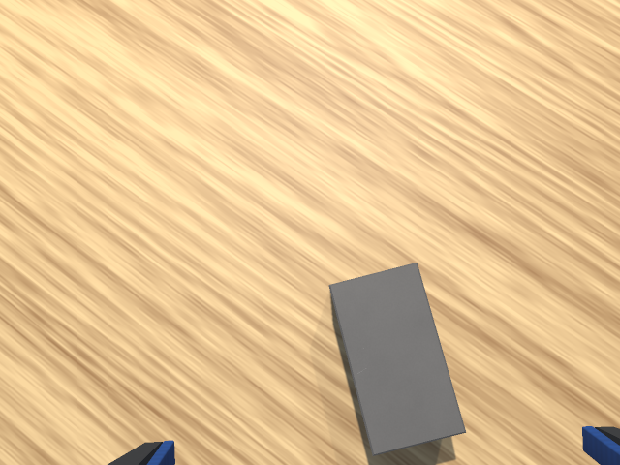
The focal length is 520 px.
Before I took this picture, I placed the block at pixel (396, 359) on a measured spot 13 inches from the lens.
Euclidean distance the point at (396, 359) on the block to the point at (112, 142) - 11.1 inches
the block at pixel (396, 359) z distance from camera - 13 inches
